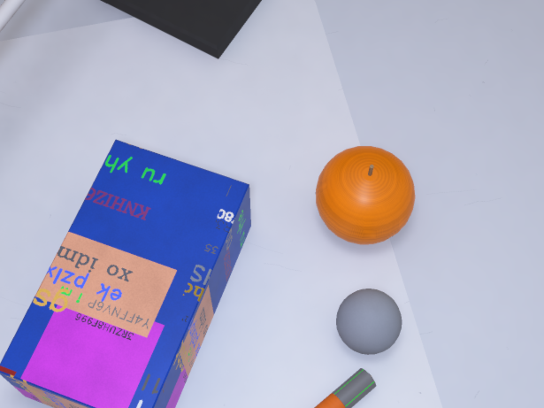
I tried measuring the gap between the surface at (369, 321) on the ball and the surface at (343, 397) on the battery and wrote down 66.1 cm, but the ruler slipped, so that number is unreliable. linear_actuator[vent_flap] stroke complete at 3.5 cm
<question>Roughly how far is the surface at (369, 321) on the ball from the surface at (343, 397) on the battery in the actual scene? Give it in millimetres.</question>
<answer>48 millimeters</answer>
